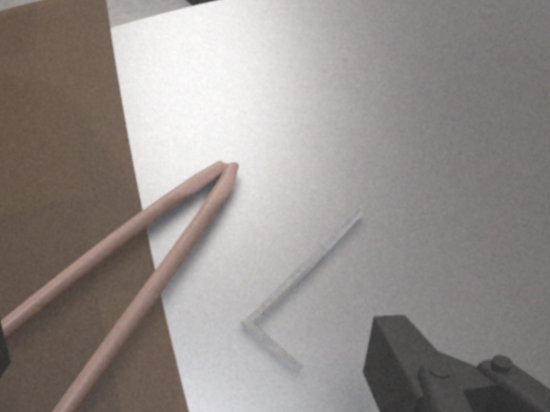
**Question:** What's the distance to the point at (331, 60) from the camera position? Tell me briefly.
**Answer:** It's about 211 millimeters away.

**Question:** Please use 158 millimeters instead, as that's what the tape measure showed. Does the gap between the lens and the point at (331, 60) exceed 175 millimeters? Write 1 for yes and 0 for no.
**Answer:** 0

